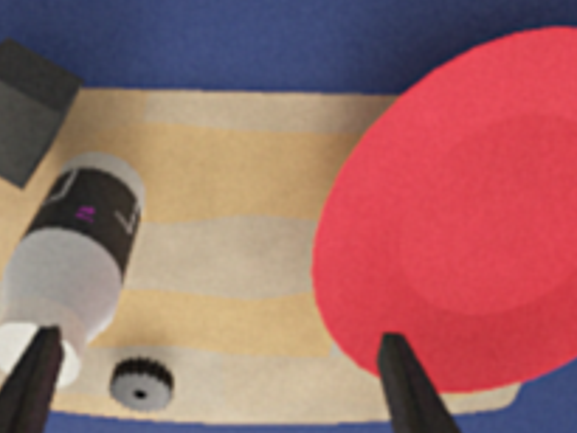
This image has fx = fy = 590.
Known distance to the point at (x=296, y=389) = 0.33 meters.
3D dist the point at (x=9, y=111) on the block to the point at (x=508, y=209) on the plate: 0.22 meters
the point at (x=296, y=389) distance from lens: 0.33 meters
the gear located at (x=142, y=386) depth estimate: 0.3 meters
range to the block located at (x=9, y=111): 0.19 meters
